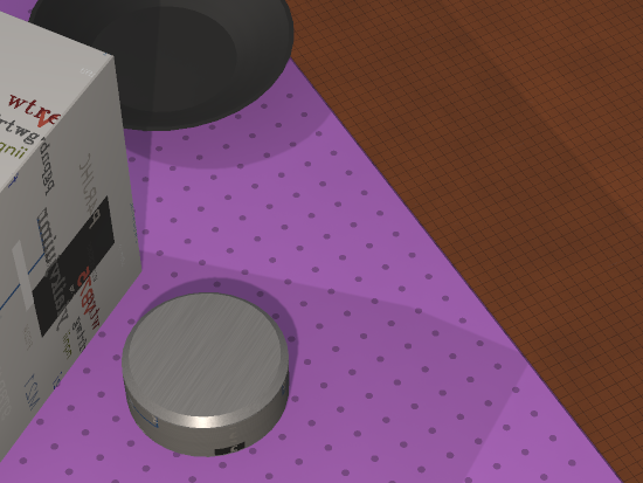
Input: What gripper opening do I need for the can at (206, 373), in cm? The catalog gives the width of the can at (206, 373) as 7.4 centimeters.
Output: 7.4
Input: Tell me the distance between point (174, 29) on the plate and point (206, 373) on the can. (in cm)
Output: 25.1
